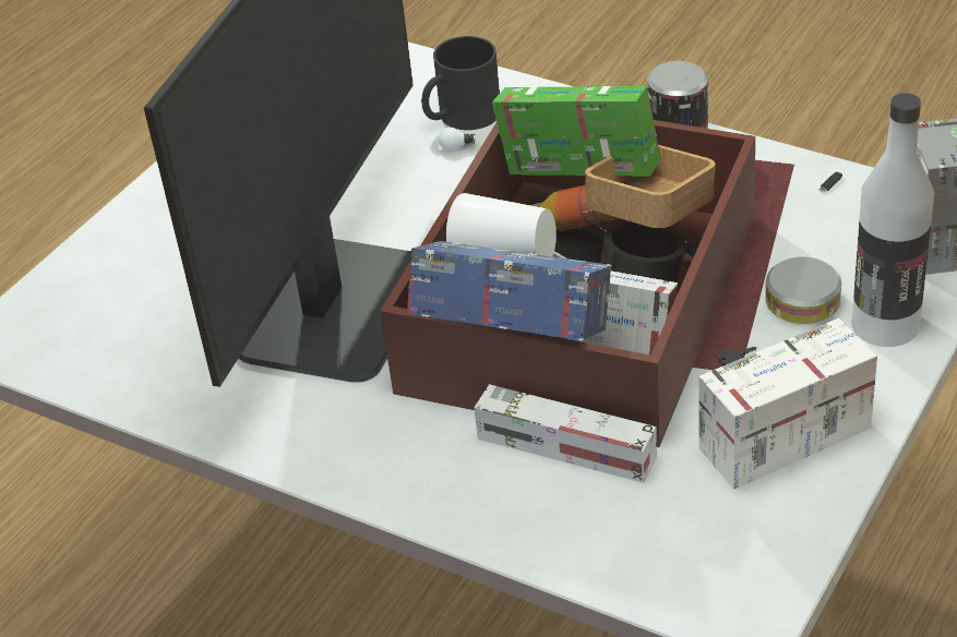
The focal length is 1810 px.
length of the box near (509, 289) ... 20 centimeters.
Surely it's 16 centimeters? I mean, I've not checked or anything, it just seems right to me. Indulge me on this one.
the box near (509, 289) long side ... 20 centimeters.
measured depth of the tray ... 197 centimeters.
